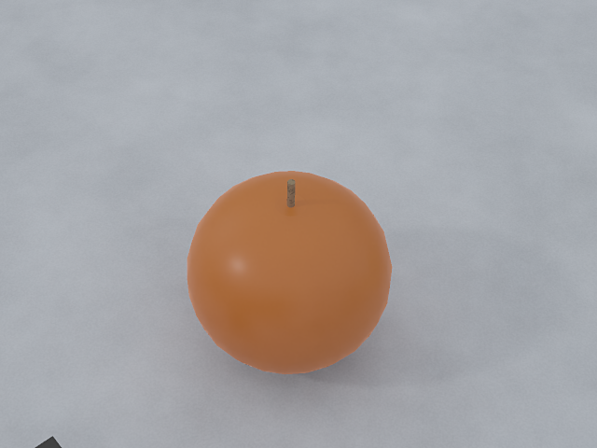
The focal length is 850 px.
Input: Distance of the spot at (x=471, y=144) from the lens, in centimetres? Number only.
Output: 39.6
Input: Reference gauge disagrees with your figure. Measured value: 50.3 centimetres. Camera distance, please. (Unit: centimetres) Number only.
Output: 50.3
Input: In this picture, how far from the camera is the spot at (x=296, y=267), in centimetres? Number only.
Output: 33.3
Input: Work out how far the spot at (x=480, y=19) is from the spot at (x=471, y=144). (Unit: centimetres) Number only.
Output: 13.7
